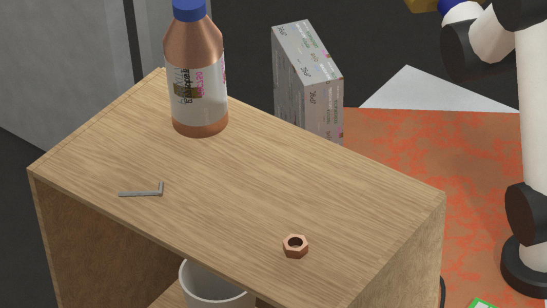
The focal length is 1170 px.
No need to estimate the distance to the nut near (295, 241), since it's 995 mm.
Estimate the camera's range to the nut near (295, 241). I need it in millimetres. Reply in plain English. The range from the camera to the nut near (295, 241) is 995 mm.
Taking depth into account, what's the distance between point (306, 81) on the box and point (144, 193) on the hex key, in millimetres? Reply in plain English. A string stretched from point (306, 81) on the box to point (144, 193) on the hex key would measure 785 mm.
